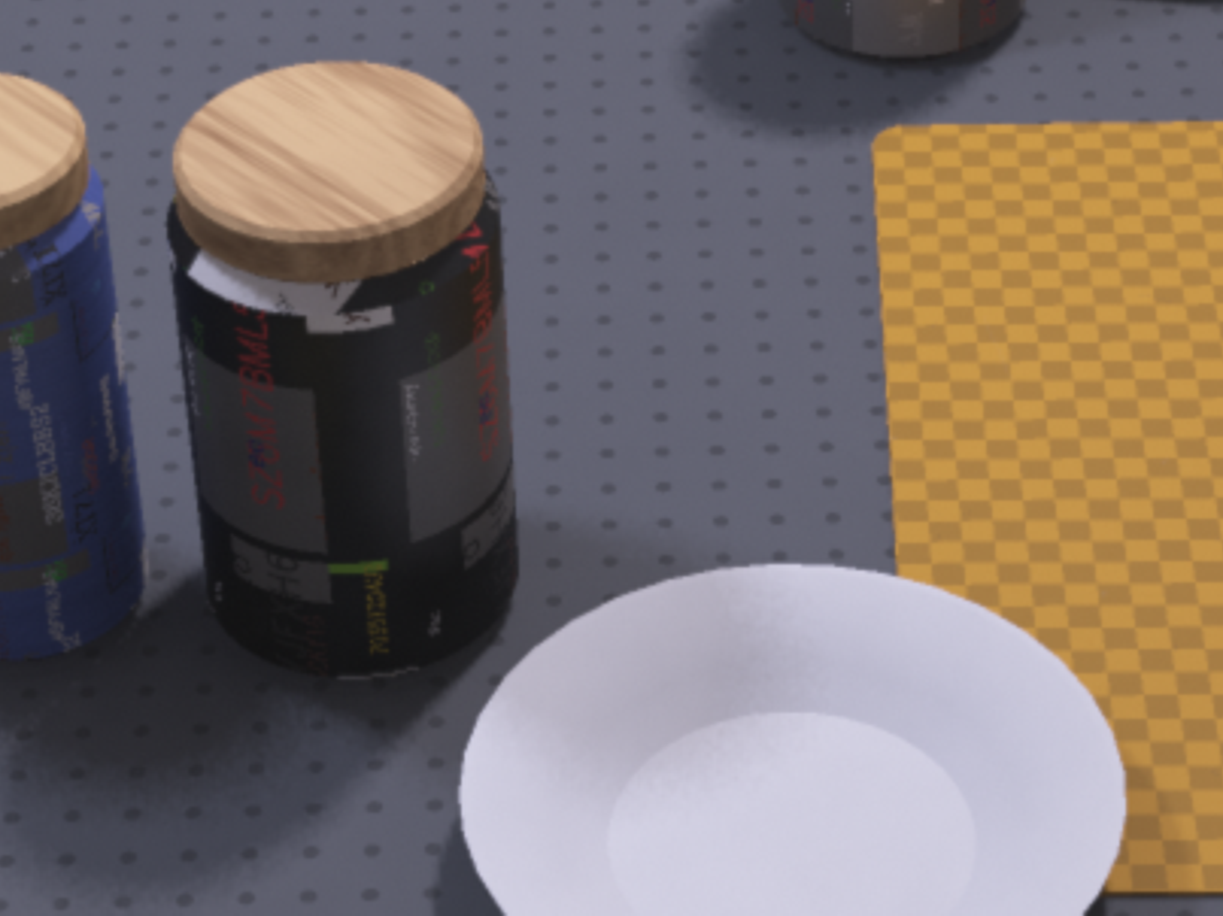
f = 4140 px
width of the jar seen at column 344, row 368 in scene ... 7.5 centimeters
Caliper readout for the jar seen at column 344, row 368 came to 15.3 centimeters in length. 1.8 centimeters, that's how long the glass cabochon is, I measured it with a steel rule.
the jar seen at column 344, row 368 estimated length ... 15.3 centimeters
